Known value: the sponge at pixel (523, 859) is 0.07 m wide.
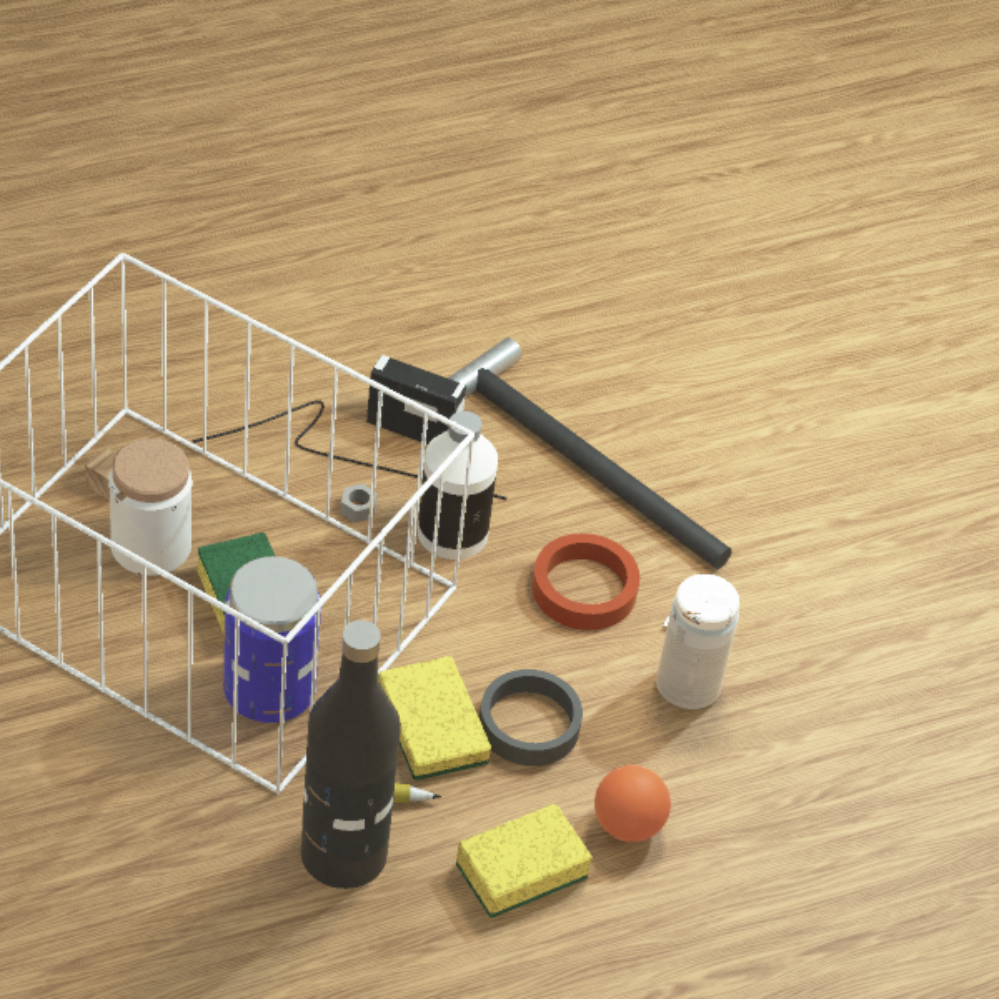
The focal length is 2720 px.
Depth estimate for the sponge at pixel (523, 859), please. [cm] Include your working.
Physical size ≈ 7.0 cm (from the question)
Edges: (508, 823), (539, 897)
Size in the image = √((539 - 508)² + (897 - 823)²) = 80 px
Depth = focal length × physical size / size in the image = 2720 × 7.0 / 80 = 238.0 cm
